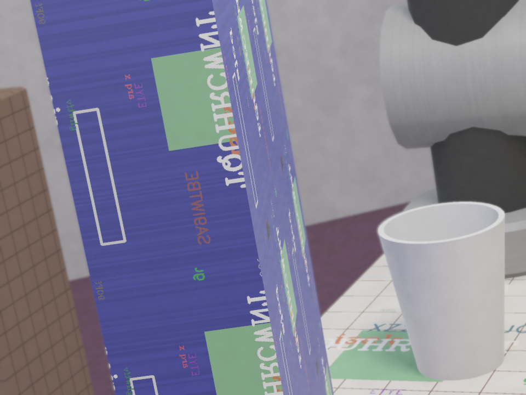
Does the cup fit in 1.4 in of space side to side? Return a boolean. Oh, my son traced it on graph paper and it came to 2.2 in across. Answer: False.
